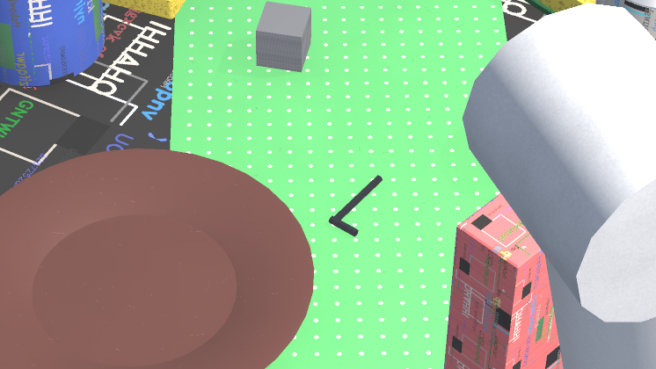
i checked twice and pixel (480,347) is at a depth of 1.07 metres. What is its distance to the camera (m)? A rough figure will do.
1.07 metres
